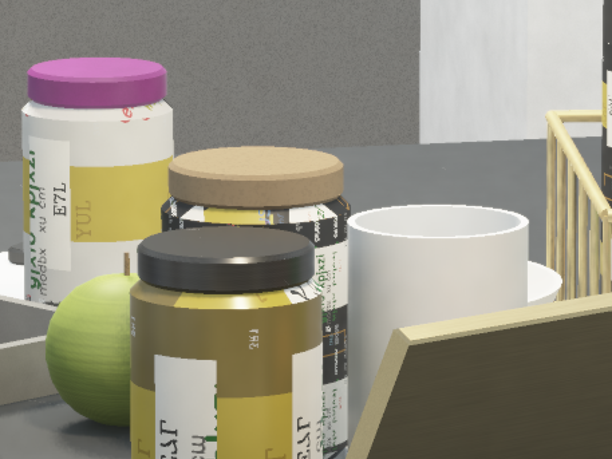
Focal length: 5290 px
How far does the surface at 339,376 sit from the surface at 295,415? 0.12m
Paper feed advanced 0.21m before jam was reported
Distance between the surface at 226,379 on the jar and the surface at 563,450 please 0.51m
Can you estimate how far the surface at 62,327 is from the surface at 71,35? 3.51m
